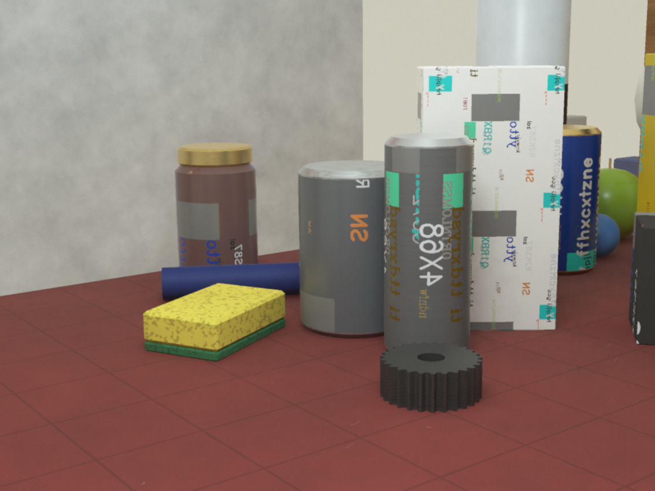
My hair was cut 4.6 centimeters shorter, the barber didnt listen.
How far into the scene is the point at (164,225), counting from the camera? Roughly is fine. 114 centimeters
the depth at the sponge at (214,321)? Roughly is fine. 56 centimeters
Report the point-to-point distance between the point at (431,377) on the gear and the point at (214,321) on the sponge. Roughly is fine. 15 centimeters
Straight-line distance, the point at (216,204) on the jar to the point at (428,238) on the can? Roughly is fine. 26 centimeters
